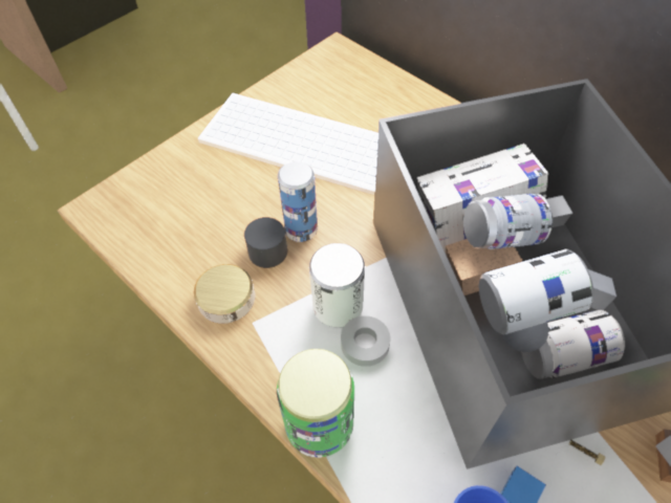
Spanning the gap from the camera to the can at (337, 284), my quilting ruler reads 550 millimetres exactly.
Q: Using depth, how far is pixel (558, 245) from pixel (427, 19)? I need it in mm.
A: 354 millimetres
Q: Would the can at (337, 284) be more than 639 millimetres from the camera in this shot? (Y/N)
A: N
